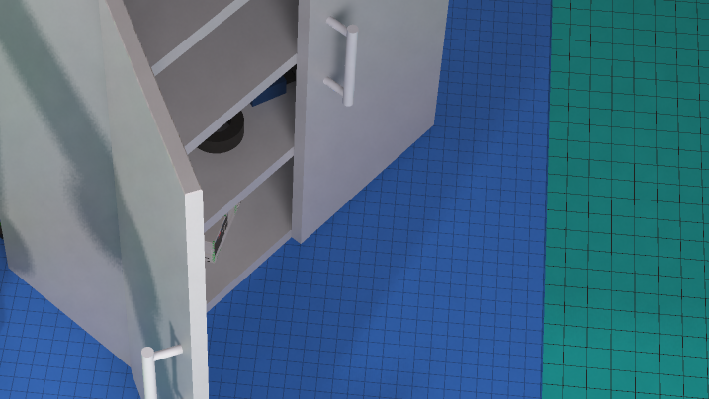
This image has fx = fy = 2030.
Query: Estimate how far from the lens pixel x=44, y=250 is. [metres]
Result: 2.08 m
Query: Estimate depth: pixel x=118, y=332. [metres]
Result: 2.08 m
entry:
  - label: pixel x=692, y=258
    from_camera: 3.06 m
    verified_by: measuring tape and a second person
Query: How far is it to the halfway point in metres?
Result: 1.53 m
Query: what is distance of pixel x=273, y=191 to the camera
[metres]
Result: 2.24 m
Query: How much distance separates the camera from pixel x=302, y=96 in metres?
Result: 2.01 m
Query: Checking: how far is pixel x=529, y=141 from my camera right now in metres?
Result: 2.31 m
